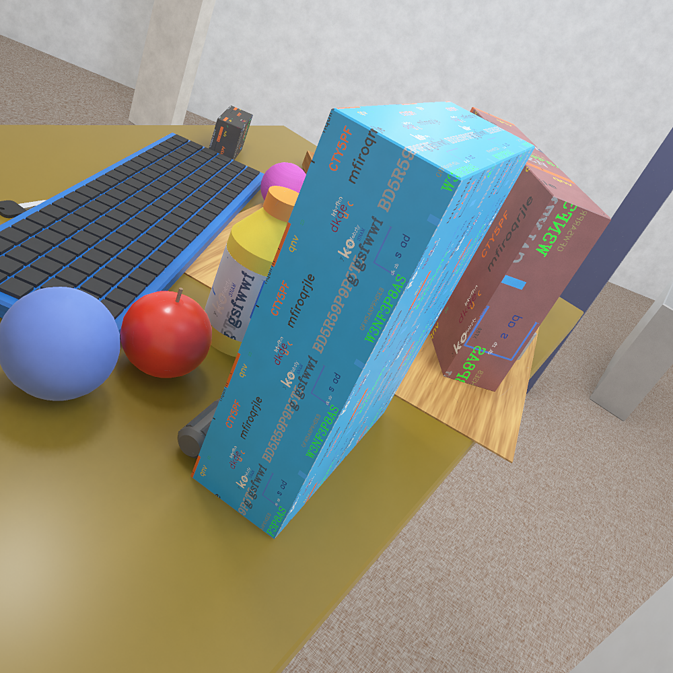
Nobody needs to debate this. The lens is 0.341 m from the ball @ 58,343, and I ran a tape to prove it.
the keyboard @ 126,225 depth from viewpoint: 0.546 m
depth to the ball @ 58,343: 0.341 m
